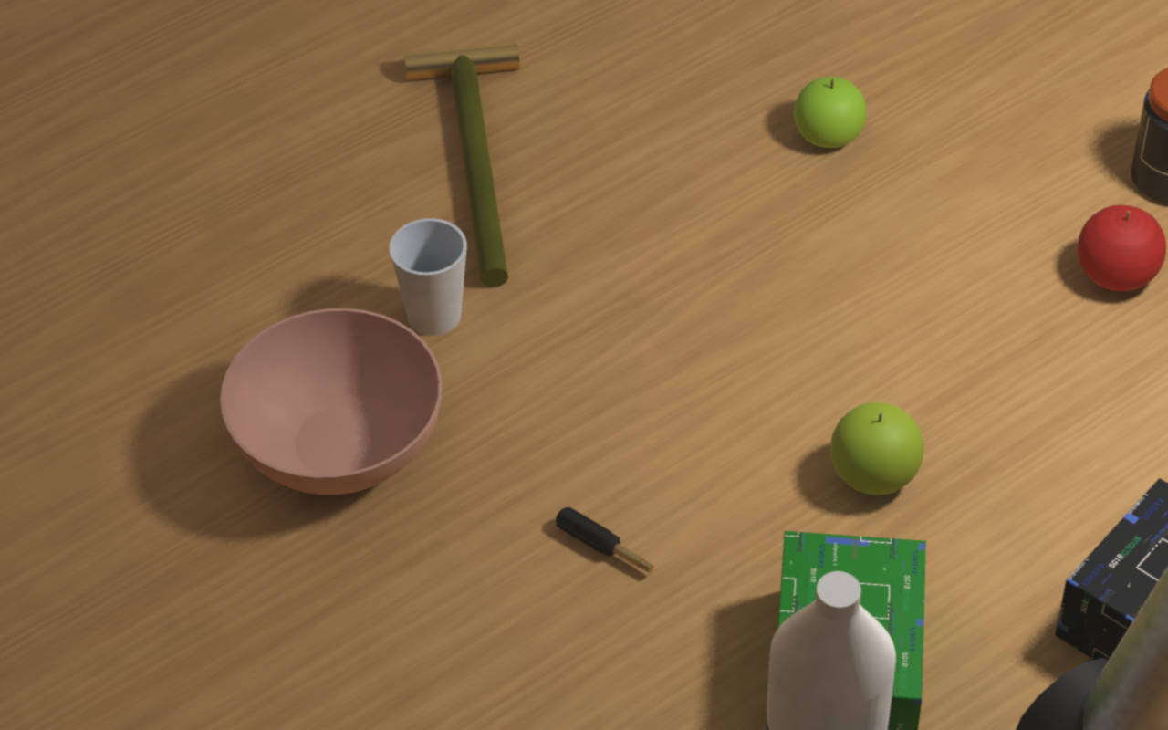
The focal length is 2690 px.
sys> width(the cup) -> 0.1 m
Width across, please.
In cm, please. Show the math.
Physical size = 10.0 cm (your figure)
Answer: 10.0 cm
